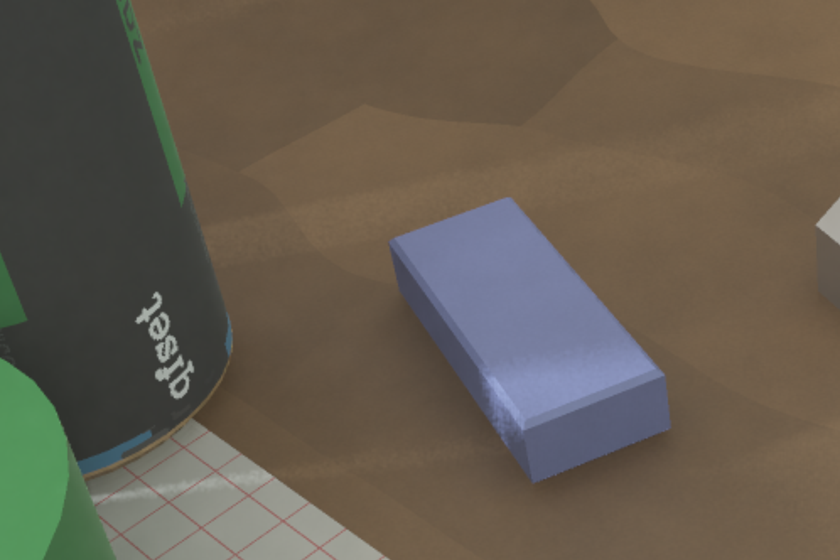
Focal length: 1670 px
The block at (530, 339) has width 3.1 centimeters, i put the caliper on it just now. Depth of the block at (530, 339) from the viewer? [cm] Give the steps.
Real size = 3.1 cm (your figure)
Edge pixels: (463, 380), (591, 292)
Size in the image = √((591 − 463)² + (380 − 292)²) = 155 px
Depth = focal length × real size ÷ size in the image = 1670 × 3.1 ÷ 155 = 33.4 cm
